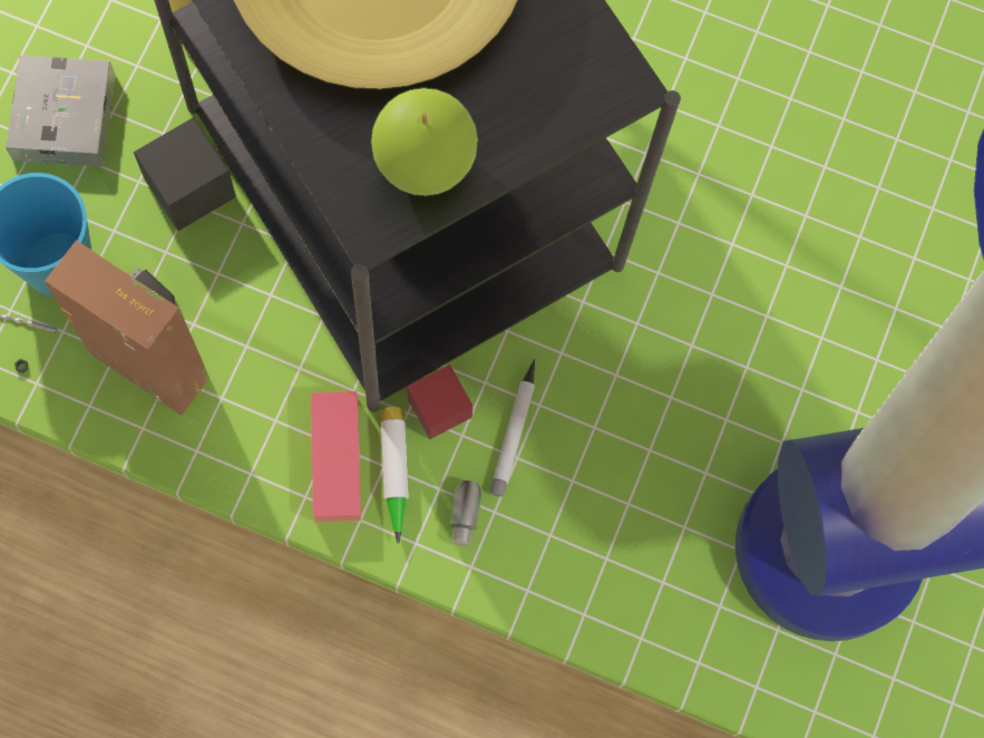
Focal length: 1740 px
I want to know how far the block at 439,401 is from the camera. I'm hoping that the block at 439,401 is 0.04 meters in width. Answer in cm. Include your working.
Real span: about 4.1 cm
Edges: (416, 414), (464, 389)
Apparent span = sqrt((464 - 416)^2 + (414 - 389)^2) = 54 px
Distance = focal length * real span / apparent span = 1740 * 4.1 / 54 = 132.1 cm
